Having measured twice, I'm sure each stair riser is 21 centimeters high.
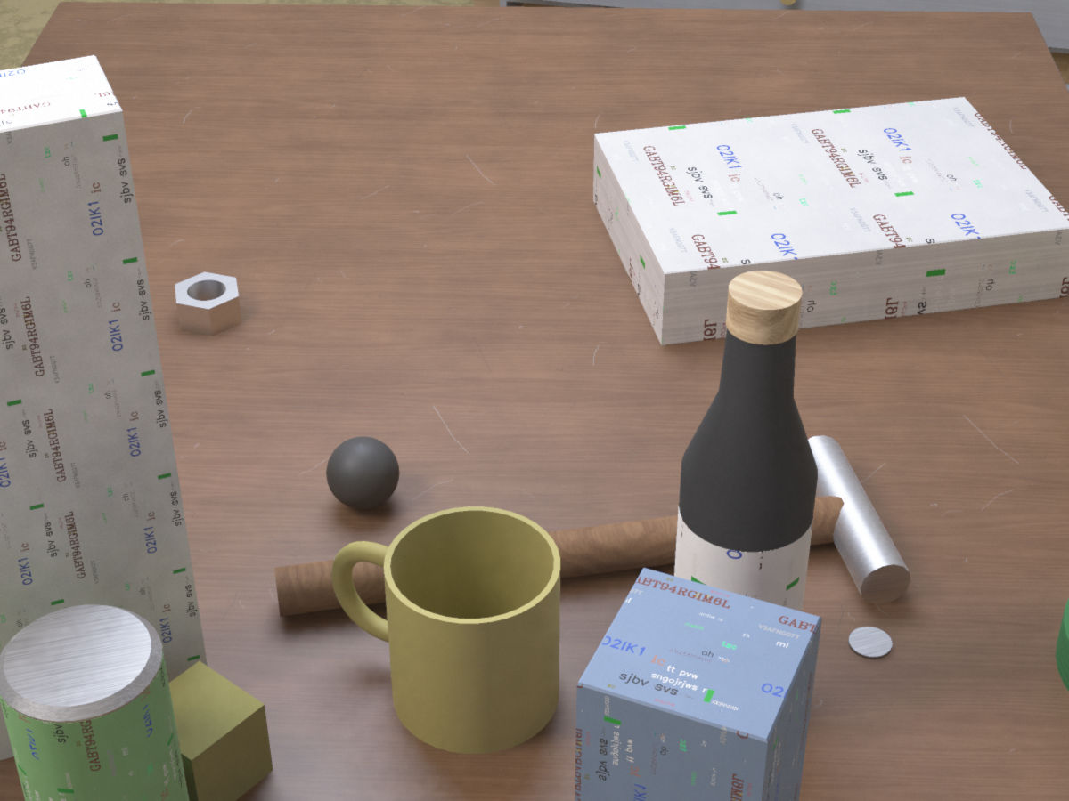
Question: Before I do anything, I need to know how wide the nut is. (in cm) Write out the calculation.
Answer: Depth ≈ 110.9 cm
Opposite edges: (177, 308), (238, 300)
Size in pixels = √((238 - 177)² + (308 - 300)²) = 62 px
Focal length ≈ 1770 px
Physical size = depth · size in pixels / focal length = 110.9 · 62 / 1770 = 3.9 cm
